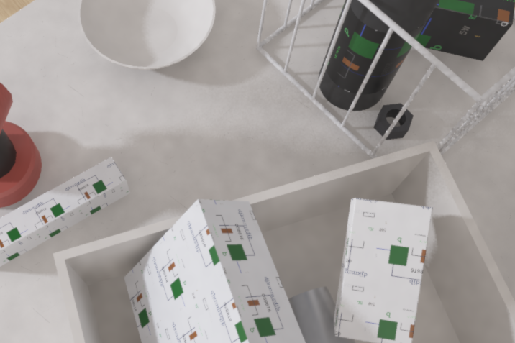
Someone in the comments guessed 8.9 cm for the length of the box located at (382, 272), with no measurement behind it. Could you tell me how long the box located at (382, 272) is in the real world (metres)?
0.123 meters.

